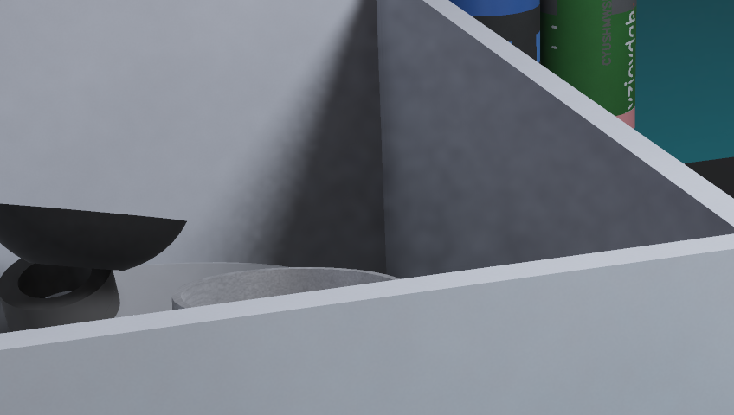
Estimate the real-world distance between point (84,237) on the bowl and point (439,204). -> 15.9 centimeters
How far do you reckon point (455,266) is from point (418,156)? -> 6.2 centimeters
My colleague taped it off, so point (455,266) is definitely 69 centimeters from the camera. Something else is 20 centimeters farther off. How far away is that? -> 89 centimeters
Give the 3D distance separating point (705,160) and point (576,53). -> 11 centimeters
